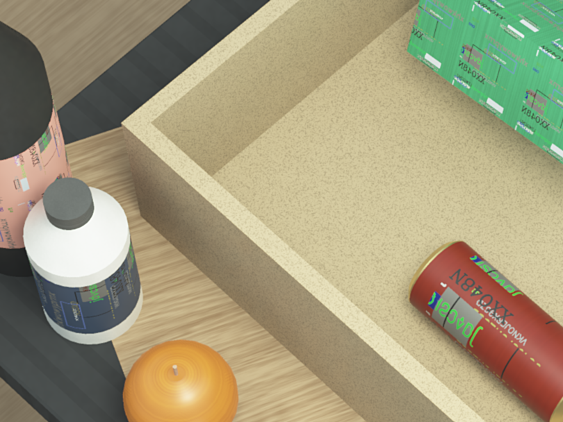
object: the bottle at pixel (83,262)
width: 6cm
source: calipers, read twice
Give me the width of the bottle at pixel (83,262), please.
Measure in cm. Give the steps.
True span = 6.0 cm, as given
Answer: 6.0 cm
